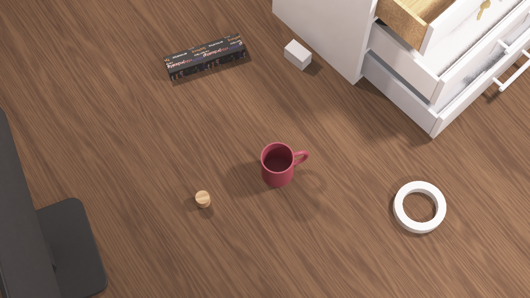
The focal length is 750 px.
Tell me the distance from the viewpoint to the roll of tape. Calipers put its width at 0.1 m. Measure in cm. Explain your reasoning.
Real size = 10.0 cm (given)
Edges: (396, 194), (442, 220)
Size in pixels = sqrt((442 - 396)^2 + (220 - 194)^2) = 53 px
Distance from the camera = focal length * real size / size in pixels = 750 * 10.0 / 53 = 141.5 cm
